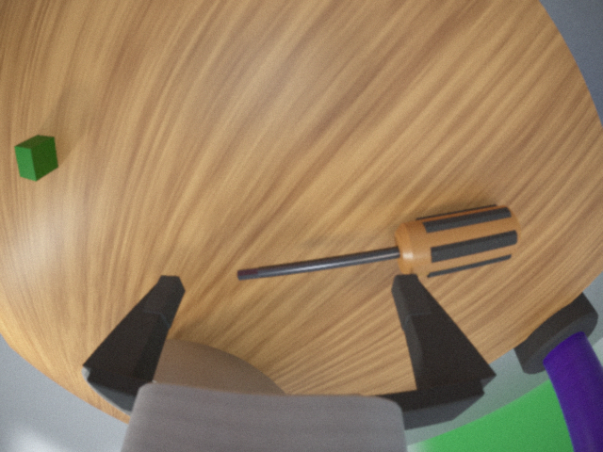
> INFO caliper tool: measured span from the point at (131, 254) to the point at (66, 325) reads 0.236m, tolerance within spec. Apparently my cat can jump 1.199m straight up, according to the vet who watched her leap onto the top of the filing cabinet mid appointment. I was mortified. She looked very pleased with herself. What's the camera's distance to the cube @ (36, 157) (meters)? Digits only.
0.106
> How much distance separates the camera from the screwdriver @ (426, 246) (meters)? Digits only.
0.116
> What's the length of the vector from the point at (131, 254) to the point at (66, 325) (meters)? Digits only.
0.236
